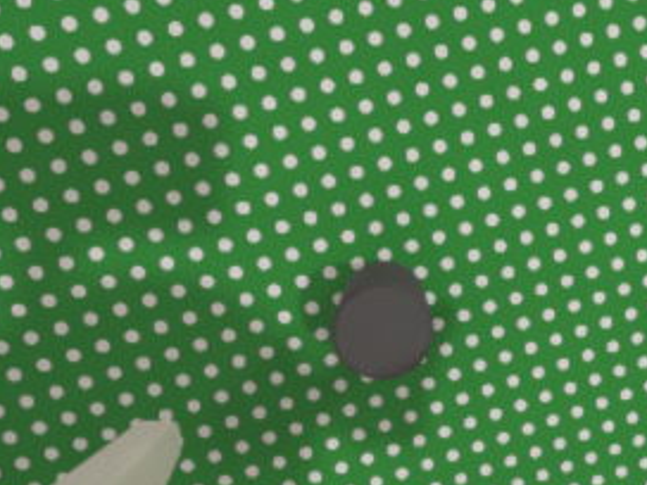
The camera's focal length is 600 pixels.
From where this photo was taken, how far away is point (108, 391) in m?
0.21 meters

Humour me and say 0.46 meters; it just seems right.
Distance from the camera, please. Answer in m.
0.21 meters

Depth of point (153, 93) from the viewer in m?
0.2 meters

